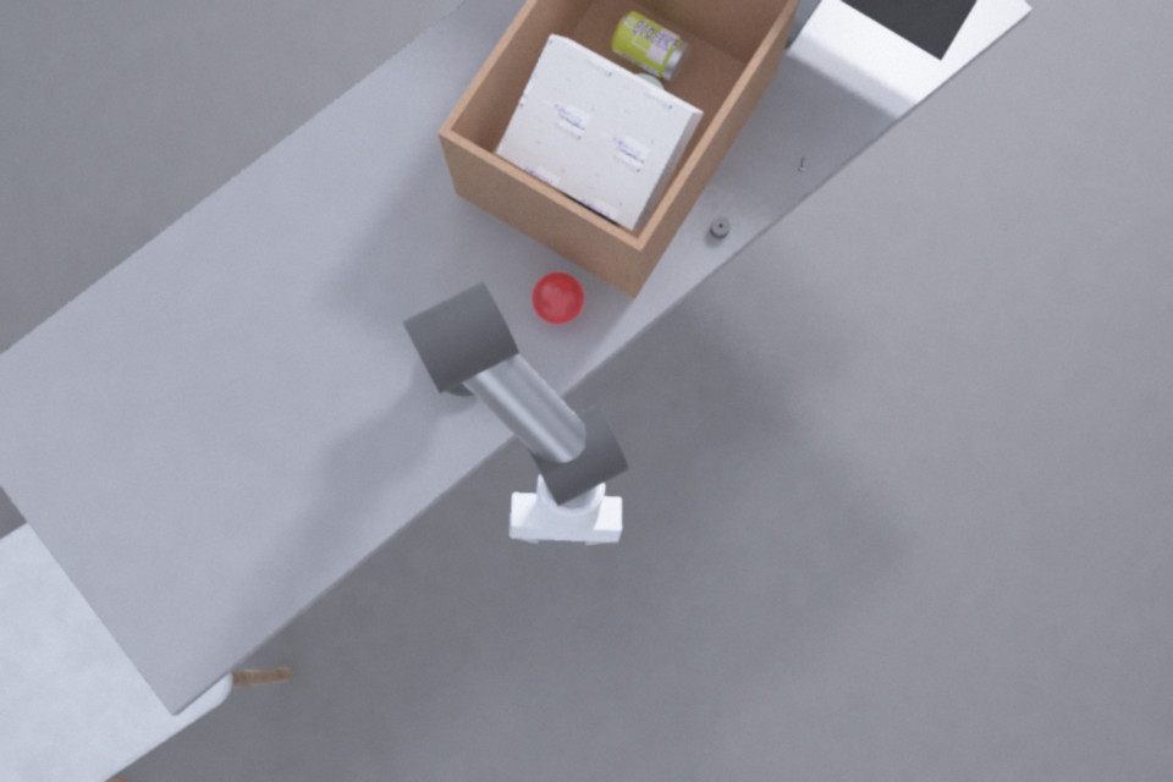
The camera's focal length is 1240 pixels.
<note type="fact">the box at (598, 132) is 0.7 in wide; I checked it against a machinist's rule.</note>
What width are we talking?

Roughly 0.7 ft. The 0.7 in figure must have the wrong number or unit.

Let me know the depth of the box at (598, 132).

Approximately 5.2 ft.

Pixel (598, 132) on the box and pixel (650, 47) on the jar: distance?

Approximately 0.8 ft.

